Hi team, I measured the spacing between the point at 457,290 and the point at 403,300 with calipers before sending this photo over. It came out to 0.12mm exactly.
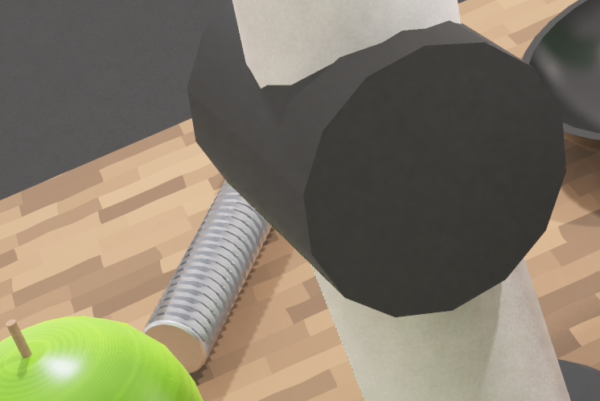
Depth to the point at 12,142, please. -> 2371mm
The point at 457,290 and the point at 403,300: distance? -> I think there's been a mix-up: it looks like 12mm, not 0.12mm.
